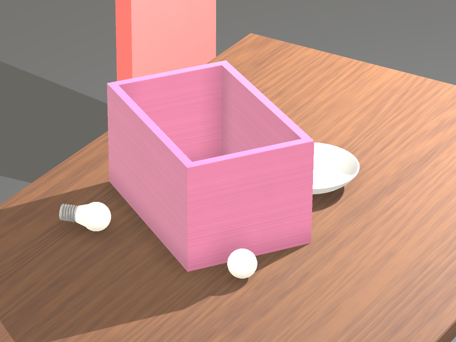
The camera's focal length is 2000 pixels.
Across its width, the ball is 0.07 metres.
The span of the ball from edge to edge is 0.07 metres.
